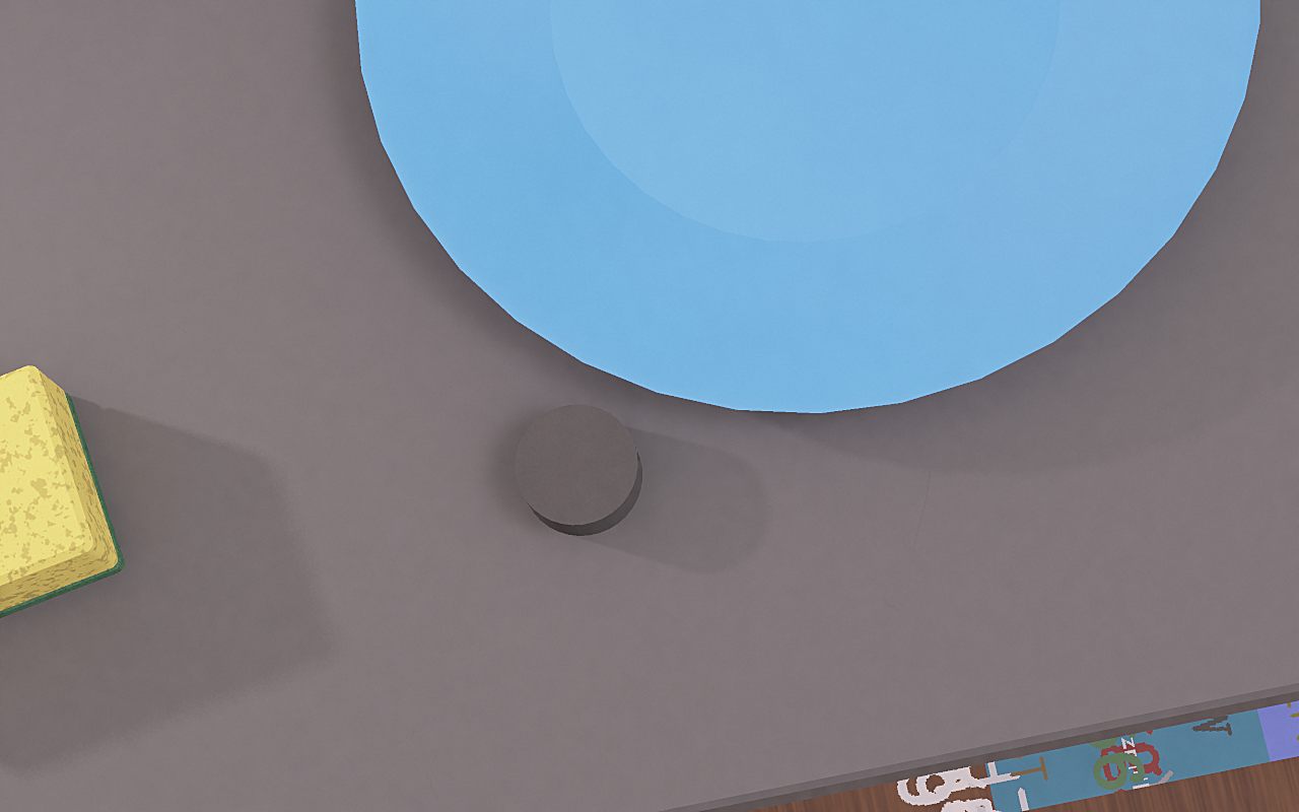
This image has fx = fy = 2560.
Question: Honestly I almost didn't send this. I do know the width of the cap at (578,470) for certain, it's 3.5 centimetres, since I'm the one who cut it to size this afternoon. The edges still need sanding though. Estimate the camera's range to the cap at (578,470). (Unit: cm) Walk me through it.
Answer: True size ≈ 3.5 cm (your figure)
Edges: (522, 492), (635, 447)
Size in pixels = √((635 − 522)² + (492 − 447)²) = 122 px
Depth = focal length × true size ÷ size in pixels = 2560 × 3.5 ÷ 122 = 73.4 cm
